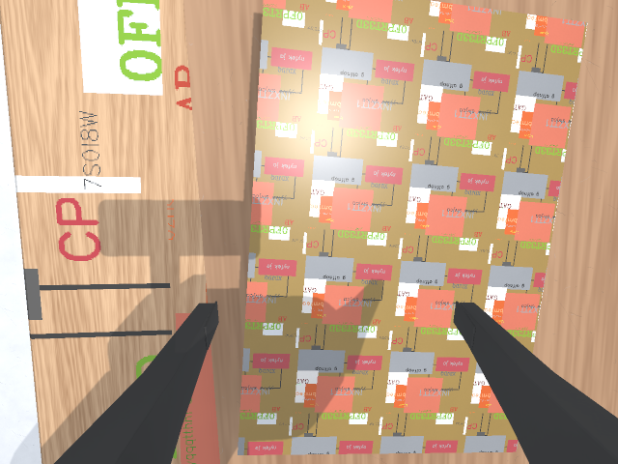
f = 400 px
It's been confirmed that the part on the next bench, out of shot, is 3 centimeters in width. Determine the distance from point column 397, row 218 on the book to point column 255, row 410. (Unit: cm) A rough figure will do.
Roughly 13 centimeters.
